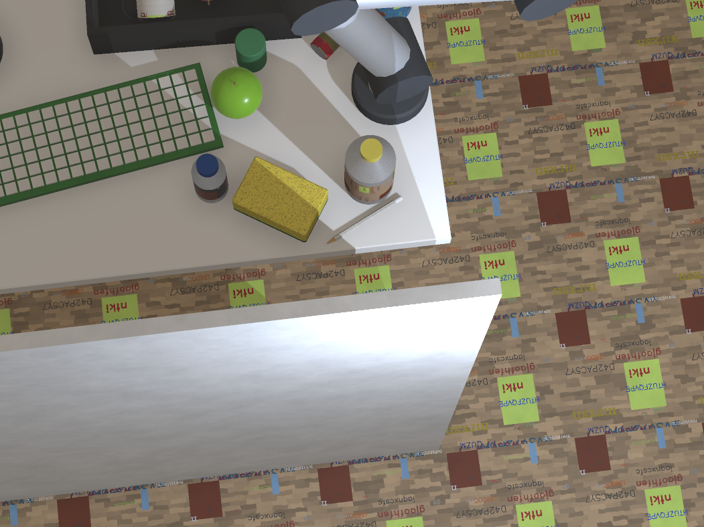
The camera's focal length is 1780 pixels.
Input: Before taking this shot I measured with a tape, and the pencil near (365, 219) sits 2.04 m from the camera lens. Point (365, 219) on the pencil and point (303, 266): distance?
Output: 0.68 m.
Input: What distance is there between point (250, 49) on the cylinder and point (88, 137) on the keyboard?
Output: 0.21 m.
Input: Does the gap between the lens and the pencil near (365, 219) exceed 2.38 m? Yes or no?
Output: No.
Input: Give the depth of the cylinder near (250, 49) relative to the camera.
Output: 2.04 m.
